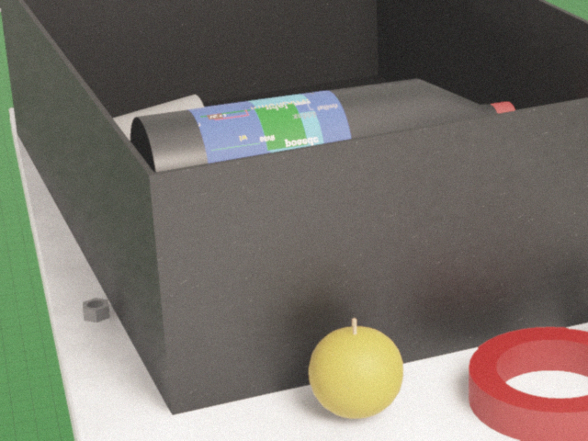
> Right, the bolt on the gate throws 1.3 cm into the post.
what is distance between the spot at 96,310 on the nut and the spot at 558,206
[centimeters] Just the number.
34.7
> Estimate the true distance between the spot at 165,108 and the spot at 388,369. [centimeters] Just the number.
46.3
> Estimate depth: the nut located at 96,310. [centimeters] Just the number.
108
